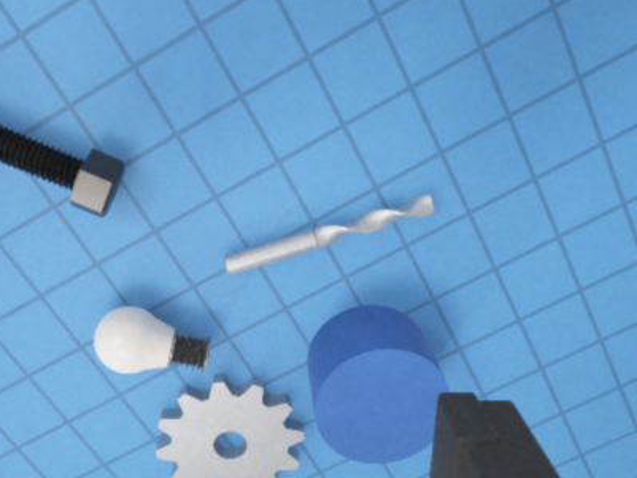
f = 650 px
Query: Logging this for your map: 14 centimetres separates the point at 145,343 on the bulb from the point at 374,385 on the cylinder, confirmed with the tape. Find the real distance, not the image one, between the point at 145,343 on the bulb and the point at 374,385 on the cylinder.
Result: 14 centimetres
